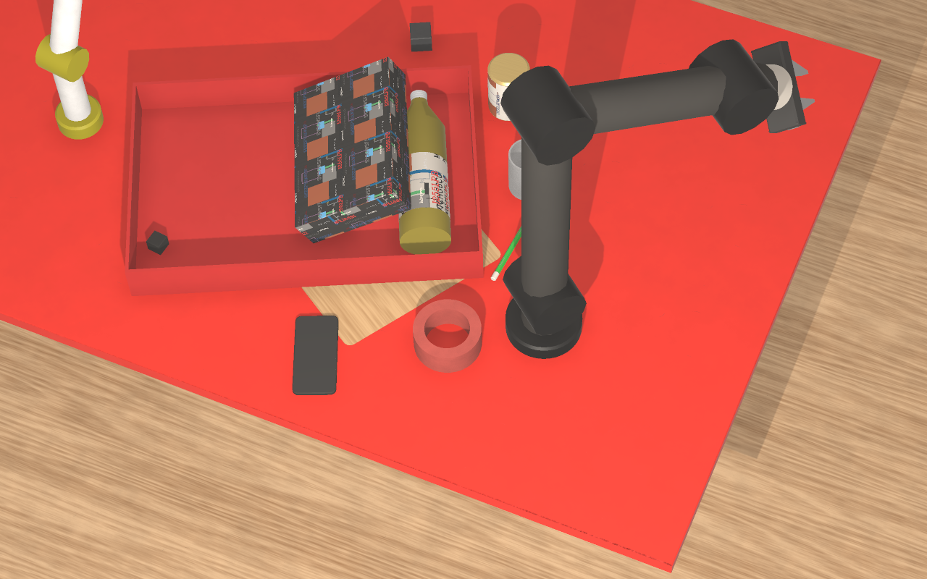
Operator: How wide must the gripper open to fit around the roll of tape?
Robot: roughly 11 cm
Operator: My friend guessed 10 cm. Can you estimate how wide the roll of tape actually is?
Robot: roughly 11 cm
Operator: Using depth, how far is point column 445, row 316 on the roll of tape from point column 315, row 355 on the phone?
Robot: roughly 23 cm
